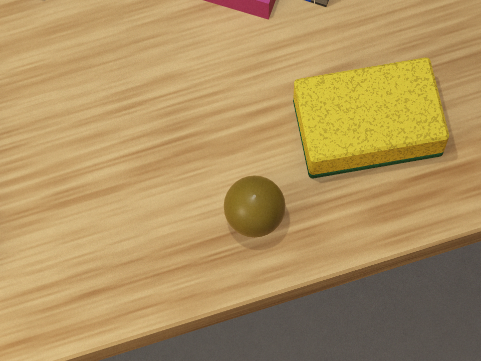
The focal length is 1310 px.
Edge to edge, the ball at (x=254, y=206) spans 39 mm.
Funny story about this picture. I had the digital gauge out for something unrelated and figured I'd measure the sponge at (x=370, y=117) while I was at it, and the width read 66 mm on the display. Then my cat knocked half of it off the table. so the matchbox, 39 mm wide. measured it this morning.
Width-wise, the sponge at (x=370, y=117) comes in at 66 mm.
